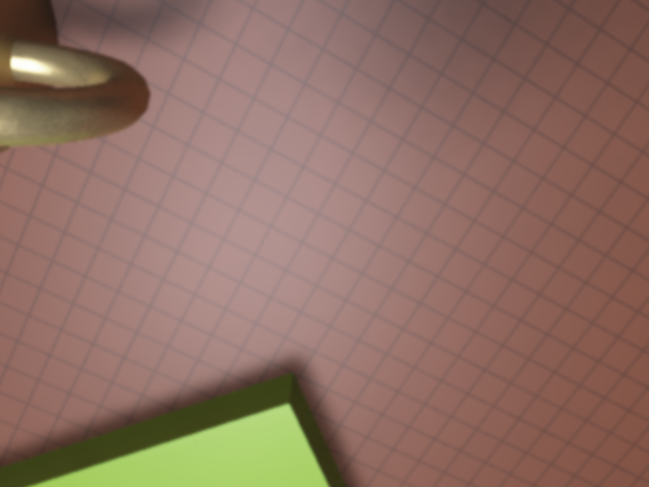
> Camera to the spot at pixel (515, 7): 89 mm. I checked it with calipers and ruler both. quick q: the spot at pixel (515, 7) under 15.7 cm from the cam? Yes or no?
Yes.
